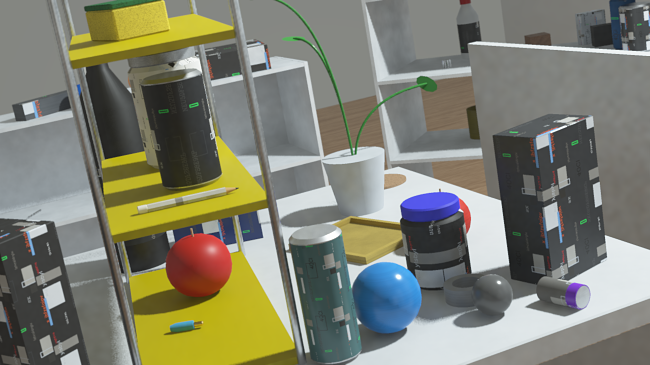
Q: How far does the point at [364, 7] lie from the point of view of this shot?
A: 244.1cm.
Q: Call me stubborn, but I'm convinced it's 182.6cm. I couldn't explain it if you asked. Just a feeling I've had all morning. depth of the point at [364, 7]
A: 244.1cm.
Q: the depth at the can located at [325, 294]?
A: 93.4cm.
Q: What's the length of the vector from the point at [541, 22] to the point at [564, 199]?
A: 512.7cm.
